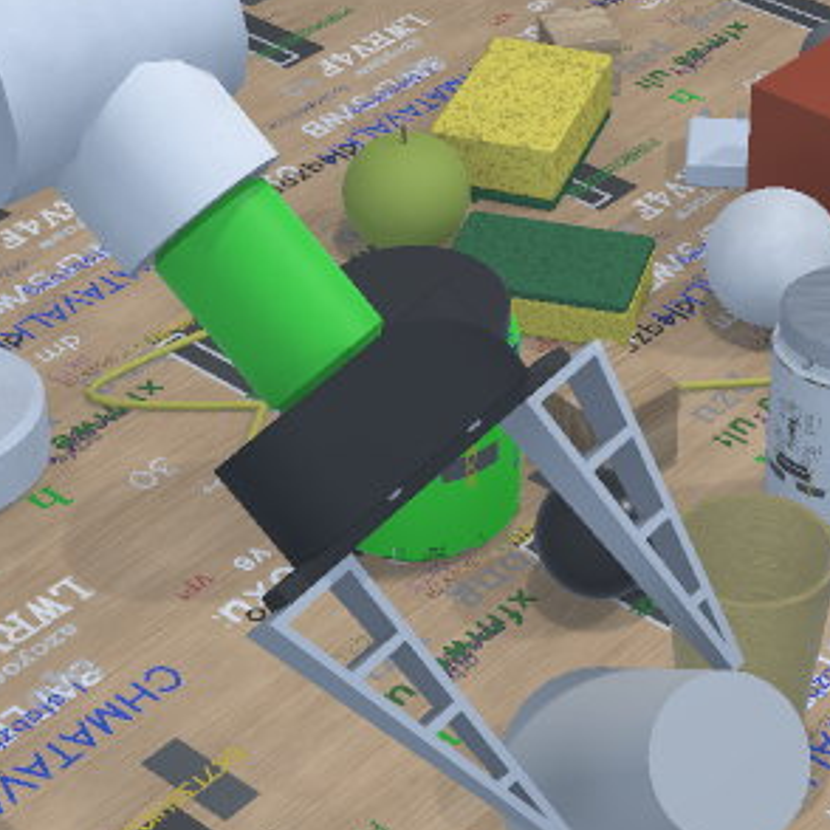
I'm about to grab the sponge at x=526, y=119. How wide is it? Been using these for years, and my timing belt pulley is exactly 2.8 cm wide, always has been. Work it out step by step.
Distance from the camera ≈ 131.2 cm
Opposite edges: (463, 79), (586, 153)
Span in the image = √((586 − 463)² + (153 − 79)²) = 144 px
Focal length ≈ 2500 px
Real span = distance from the camera × span in the image ÷ focal length = 131.2 × 144 ÷ 2500 = 7.6 cm
